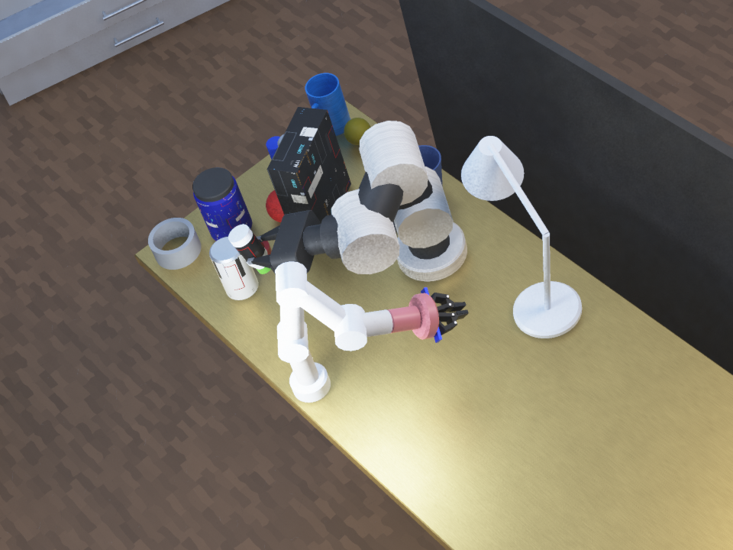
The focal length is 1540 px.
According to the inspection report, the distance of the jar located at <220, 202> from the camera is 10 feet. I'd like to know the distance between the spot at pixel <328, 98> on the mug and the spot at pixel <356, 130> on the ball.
It comes to 0.3 feet.
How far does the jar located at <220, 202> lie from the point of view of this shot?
According to the information above, 10 feet.
